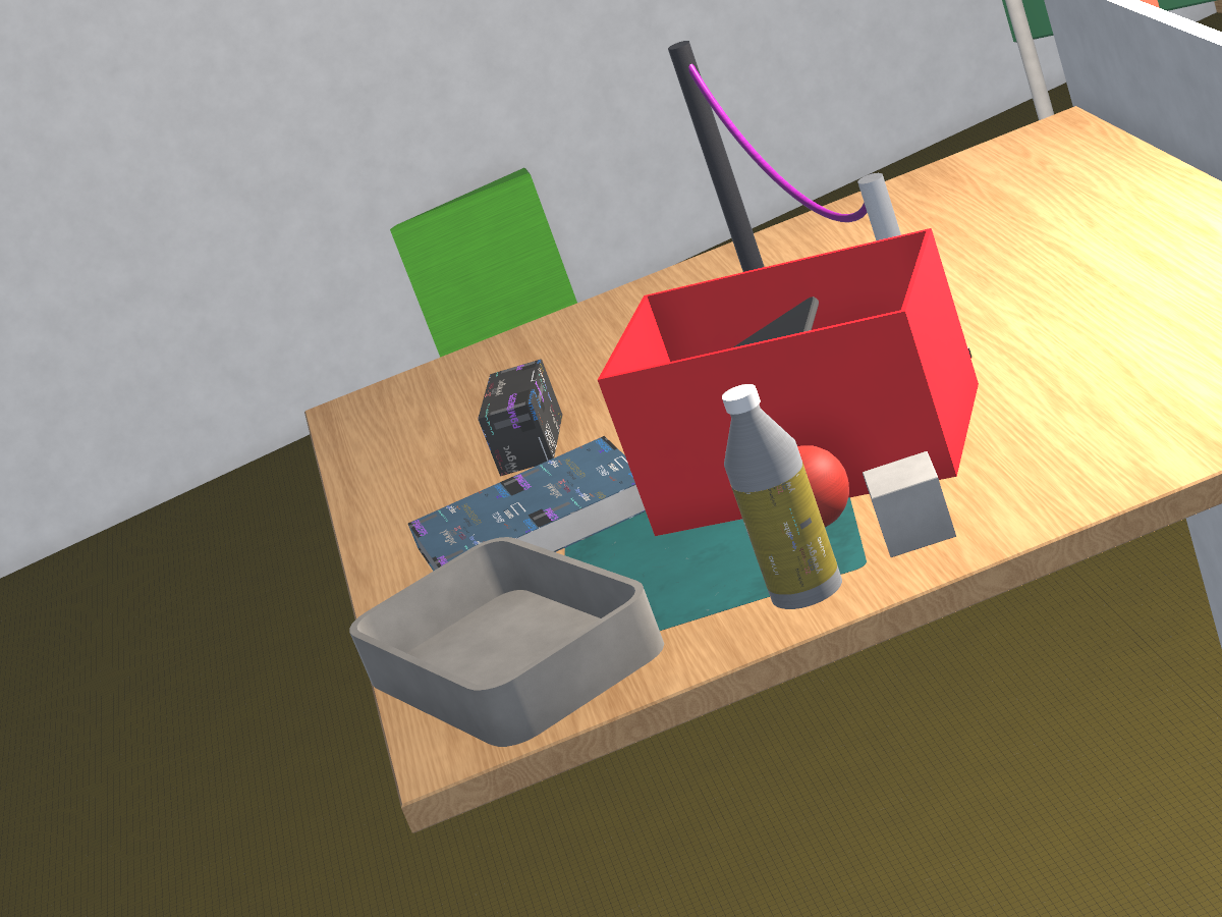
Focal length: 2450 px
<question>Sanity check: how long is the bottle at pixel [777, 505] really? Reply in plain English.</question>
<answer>I'd put the bottle at pixel [777, 505] at 0.2 m.</answer>
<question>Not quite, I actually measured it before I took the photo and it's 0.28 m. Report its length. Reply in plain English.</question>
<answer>It's 0.28 m long.</answer>
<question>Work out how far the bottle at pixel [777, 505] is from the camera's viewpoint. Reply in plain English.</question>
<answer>The camera is 2.87 m from the bottle at pixel [777, 505].</answer>
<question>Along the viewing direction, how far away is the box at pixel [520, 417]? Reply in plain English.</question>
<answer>The camera is 3.58 m from the box at pixel [520, 417].</answer>
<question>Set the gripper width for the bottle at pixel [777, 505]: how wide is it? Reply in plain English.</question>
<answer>0.09 m wide.</answer>
